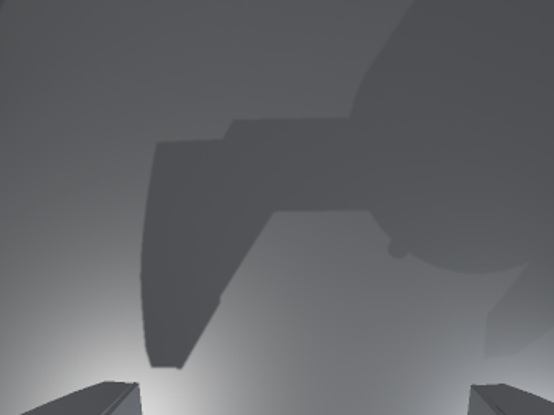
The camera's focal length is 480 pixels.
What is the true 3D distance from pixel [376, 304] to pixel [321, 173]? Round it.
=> About 4 cm apart.
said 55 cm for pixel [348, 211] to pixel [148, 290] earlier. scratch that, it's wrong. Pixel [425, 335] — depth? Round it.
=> About 12 cm.
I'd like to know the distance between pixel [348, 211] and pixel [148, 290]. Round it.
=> Just about 6 cm.
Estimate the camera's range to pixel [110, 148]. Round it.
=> That's 13 cm.
